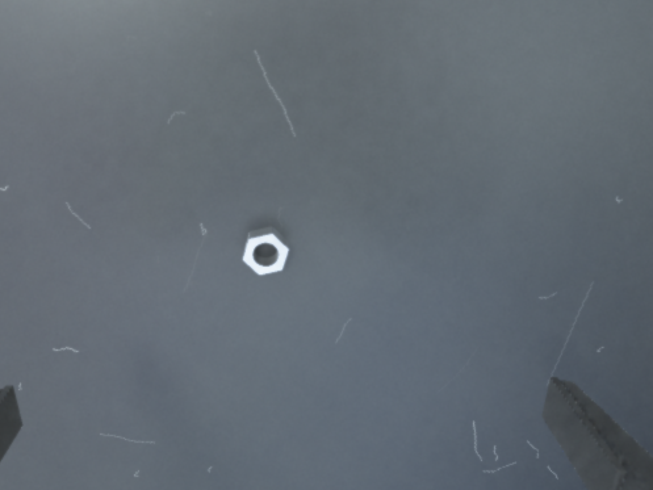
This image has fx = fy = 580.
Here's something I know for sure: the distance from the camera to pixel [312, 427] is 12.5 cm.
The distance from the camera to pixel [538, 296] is 11.6 cm.
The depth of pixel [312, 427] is 12.5 cm.
